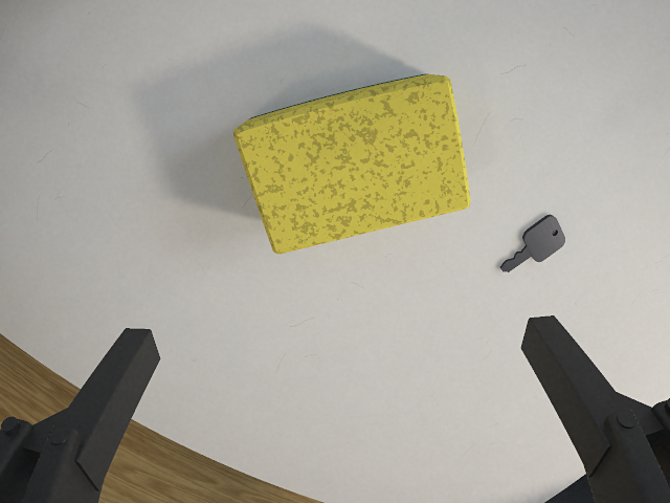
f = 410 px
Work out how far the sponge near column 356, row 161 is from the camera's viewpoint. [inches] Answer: Somewhere near 6.3 inches.
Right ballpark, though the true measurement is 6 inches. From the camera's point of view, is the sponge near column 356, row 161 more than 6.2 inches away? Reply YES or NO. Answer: NO
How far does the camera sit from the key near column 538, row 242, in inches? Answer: That's 8 inches.
